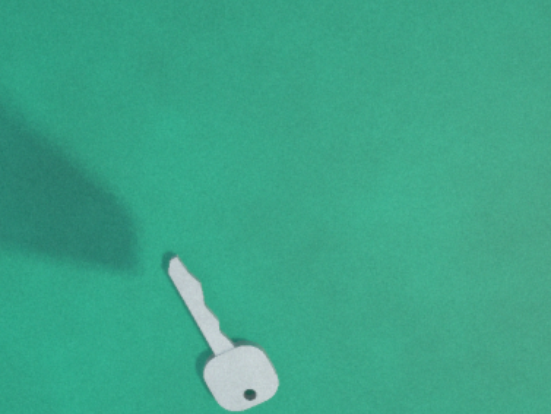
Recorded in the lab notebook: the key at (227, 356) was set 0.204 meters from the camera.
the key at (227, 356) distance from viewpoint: 0.204 meters
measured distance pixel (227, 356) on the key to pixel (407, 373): 0.054 meters
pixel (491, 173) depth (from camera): 0.198 meters
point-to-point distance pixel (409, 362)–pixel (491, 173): 0.058 meters
